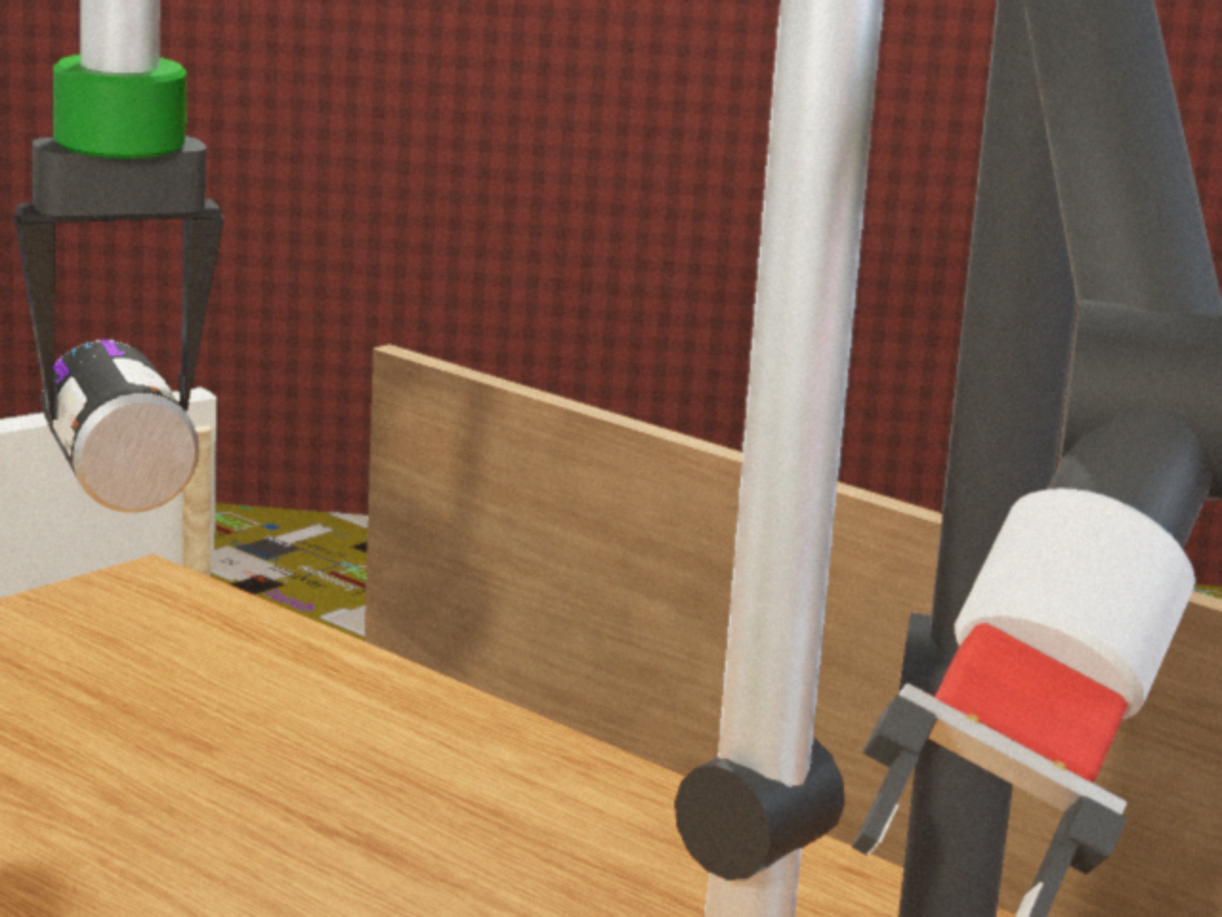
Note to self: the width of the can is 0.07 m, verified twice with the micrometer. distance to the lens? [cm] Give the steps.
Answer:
Physical size ≈ 7.0 cm (as stated)
Endpoints: (67, 461), (170, 392)
Apparent size = √((170 - 67)² + (461 - 392)²) = 124 px
Focal length ≈ 2320 px
Depth = focal length · physical size / apparent size = 2320 · 7.0 / 124 = 131.0 cm
